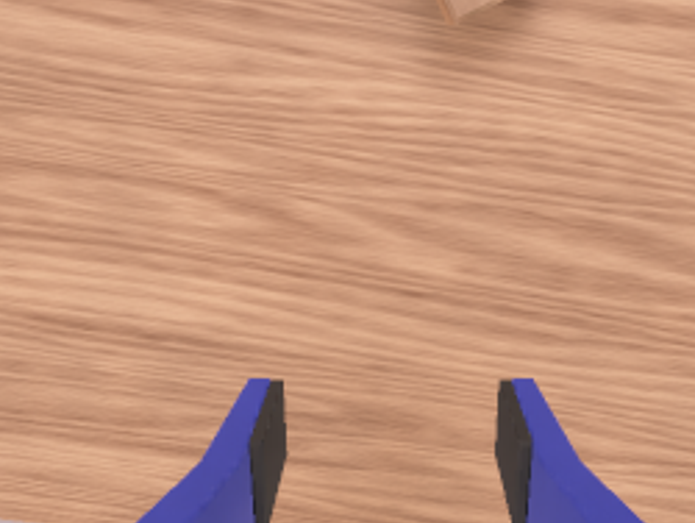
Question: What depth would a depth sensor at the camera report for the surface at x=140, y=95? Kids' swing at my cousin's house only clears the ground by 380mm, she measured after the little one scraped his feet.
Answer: 193mm

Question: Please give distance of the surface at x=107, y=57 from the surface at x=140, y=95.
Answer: 15mm

